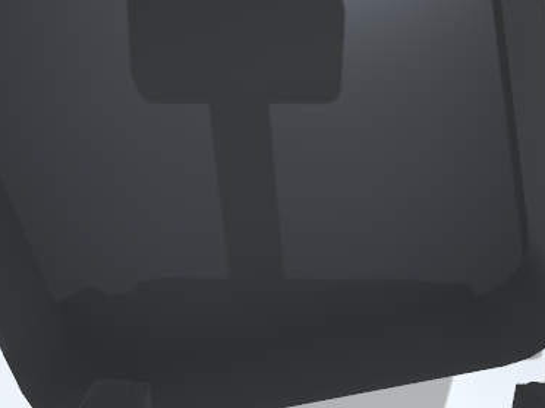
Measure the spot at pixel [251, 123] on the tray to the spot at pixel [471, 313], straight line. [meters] 0.079
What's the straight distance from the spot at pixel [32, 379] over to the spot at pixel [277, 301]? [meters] 0.067
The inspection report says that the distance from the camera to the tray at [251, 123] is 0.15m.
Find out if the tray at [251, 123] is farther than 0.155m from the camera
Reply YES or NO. NO
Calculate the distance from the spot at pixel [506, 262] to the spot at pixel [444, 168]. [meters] 0.033
